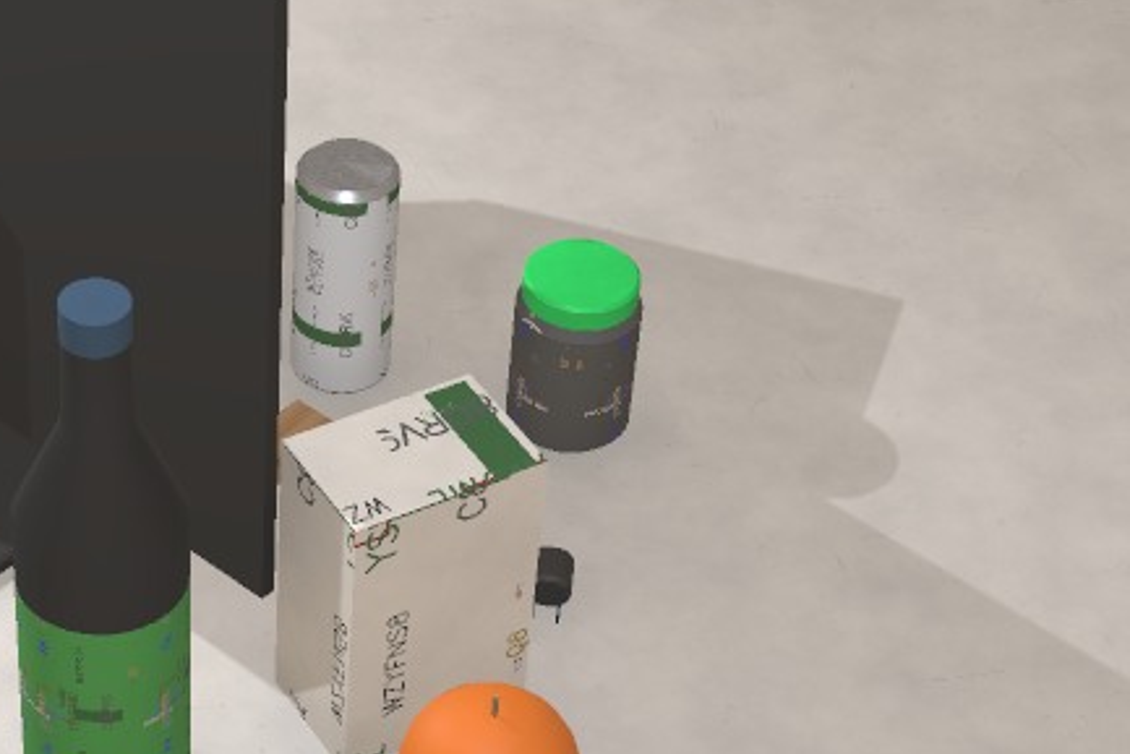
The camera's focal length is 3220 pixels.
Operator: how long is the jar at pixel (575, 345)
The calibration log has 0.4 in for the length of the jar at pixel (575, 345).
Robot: That 0.4 in doesn't fit this picture. I'd estimate 0.4 feet.
